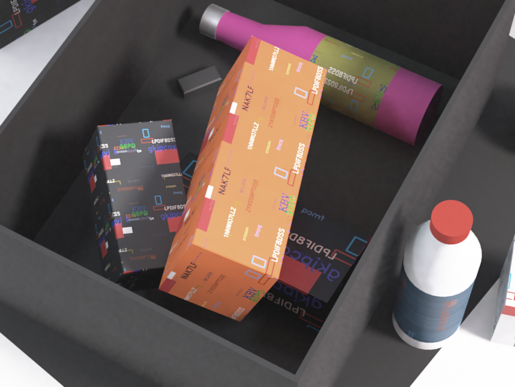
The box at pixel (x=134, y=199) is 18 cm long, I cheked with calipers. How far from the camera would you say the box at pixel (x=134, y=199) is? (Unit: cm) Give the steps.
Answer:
True size = 18.0 cm (as stated)
Opposite edges: (125, 123), (153, 288)
Size in pixels = √((153 − 125)² + (288 − 123)²) = 167 px
Focal length ≈ 1230 px
Depth = focal length × true size ÷ size in pixels = 1230 × 18.0 ÷ 167 = 132.6 cm
